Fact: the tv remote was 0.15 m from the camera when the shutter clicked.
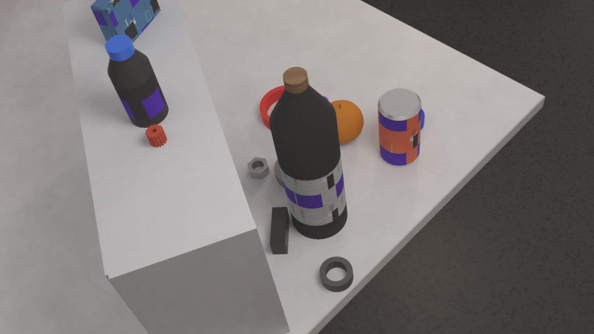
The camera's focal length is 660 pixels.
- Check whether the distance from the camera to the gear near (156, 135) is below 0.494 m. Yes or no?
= No
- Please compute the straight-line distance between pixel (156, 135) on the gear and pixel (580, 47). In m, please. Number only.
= 1.892
